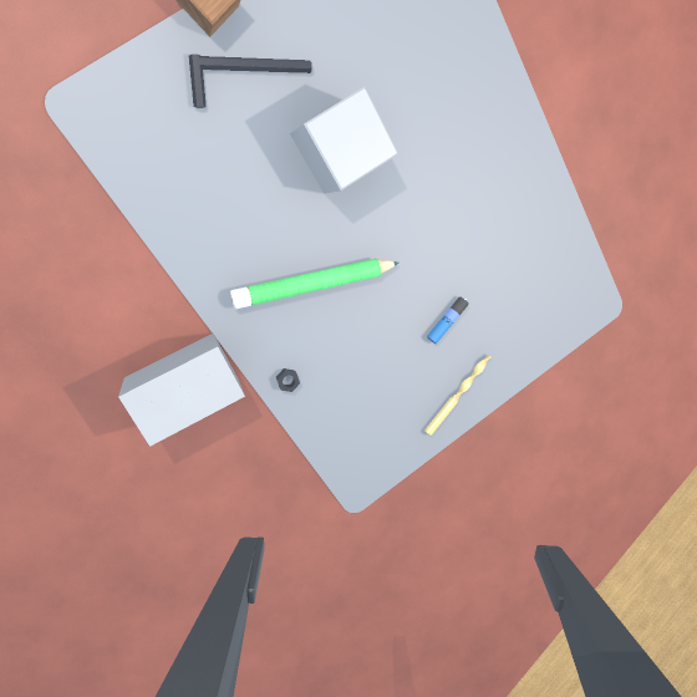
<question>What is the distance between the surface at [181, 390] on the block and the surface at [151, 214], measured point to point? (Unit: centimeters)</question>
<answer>12.5 cm</answer>
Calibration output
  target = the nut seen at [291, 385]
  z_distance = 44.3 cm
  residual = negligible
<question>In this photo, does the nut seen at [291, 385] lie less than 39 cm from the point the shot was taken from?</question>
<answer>Nope</answer>
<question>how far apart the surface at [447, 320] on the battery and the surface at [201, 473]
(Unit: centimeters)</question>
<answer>23.6 cm</answer>
